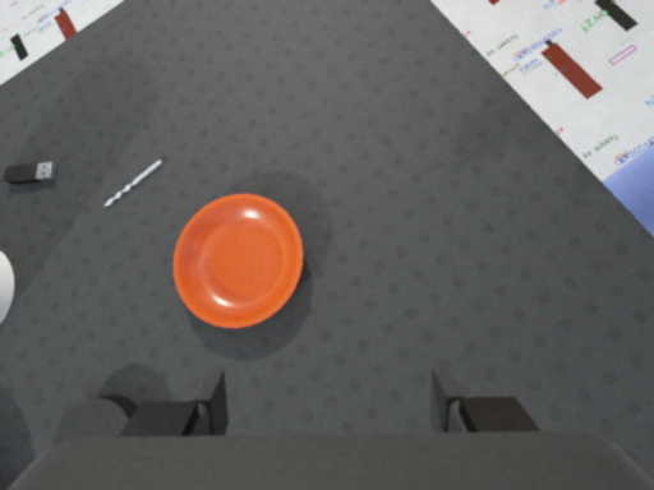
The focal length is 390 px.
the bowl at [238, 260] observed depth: 0.25 m
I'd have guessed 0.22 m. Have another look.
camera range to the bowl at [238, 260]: 0.25 m
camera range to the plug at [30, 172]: 0.29 m
